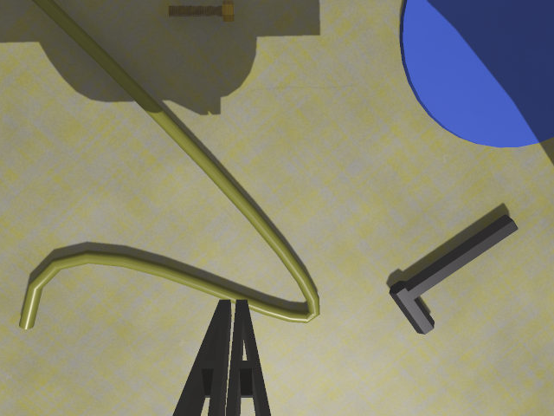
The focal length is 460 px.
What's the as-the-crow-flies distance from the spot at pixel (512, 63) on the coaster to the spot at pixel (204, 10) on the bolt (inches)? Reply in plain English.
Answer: Taking depth into account, the spot at pixel (512, 63) on the coaster and the spot at pixel (204, 10) on the bolt are 4.7 inches apart.
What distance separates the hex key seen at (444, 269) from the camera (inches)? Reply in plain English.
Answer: The z-distance from the camera to the hex key seen at (444, 269) is 7.6 inches.
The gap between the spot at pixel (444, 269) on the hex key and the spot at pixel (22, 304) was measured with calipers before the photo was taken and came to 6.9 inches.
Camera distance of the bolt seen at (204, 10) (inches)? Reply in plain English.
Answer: Seen from the camera, the bolt seen at (204, 10) lies at a depth of 6.5 inches.
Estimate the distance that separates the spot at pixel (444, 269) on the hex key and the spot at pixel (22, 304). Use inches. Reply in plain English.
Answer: The Euclidean distance from the spot at pixel (444, 269) on the hex key to the spot at pixel (22, 304) measures 6.9 inches.
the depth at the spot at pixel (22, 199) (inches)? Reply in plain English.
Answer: The camera sees the spot at pixel (22, 199) at a depth of 7.2 inches.
